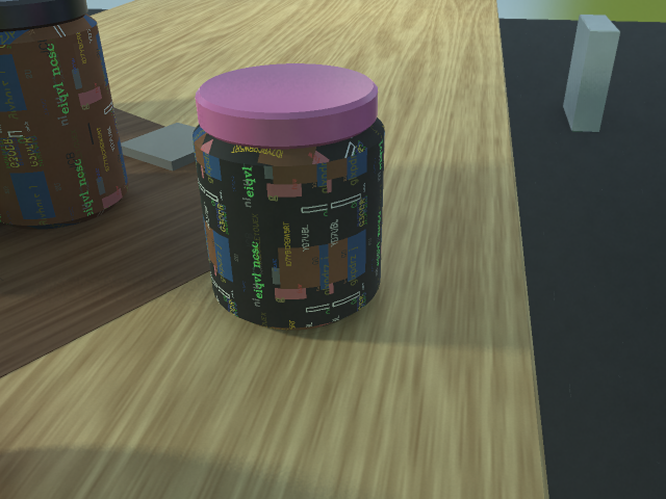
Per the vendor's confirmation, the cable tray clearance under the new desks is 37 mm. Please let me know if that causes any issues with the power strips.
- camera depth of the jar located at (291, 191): 253 mm
